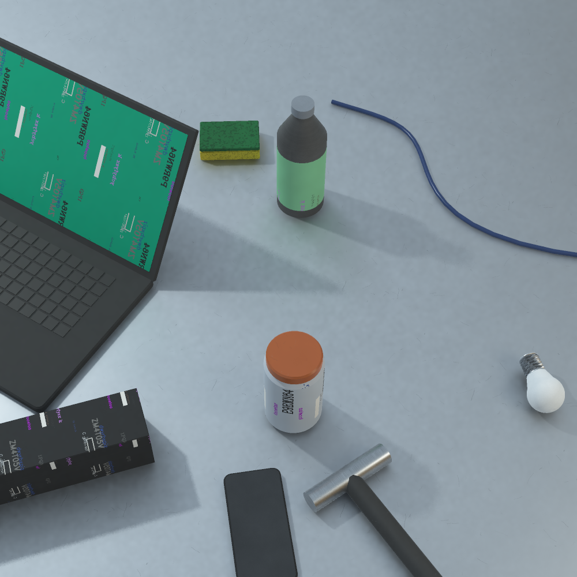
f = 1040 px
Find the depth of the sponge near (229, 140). 152.3 centimeters
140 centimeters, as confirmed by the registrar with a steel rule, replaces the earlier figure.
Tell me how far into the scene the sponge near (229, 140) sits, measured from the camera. 140 centimeters
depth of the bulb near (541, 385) 116 centimeters
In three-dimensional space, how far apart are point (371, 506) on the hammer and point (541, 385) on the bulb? 23.9 centimeters
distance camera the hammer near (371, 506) 109.1 centimeters
